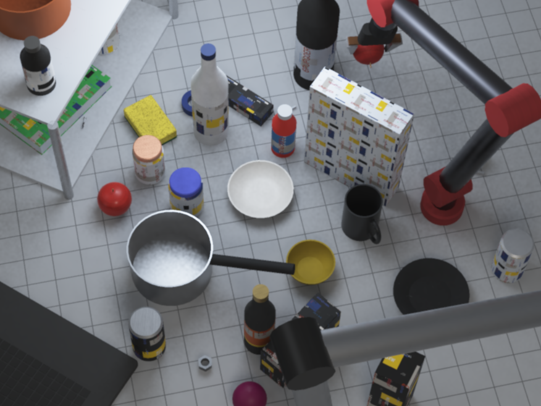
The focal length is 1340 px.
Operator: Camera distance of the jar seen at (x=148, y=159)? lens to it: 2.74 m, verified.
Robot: It's 2.74 m, as stated.
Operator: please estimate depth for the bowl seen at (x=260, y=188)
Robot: The camera is 2.83 m from the bowl seen at (x=260, y=188).
